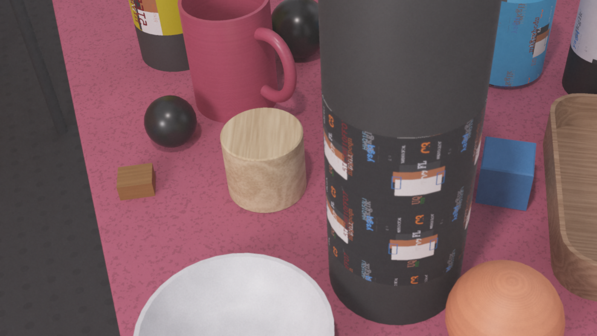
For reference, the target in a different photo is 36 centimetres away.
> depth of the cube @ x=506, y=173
51 centimetres
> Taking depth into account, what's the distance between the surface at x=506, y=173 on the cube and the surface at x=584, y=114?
12 centimetres
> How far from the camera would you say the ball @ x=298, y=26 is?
65 centimetres
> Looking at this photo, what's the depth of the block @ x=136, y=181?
55 centimetres
